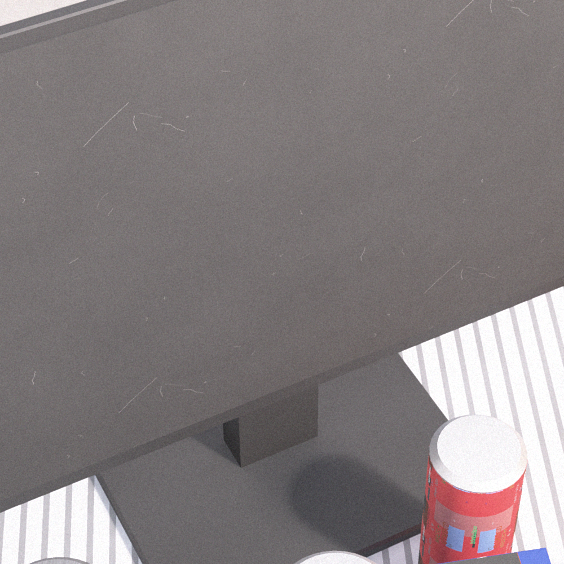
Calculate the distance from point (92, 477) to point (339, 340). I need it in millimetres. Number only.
191

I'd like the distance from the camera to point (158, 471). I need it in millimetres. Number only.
988

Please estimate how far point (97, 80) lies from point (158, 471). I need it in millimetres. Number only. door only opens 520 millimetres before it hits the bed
347

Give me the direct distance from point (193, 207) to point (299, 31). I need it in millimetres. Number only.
109

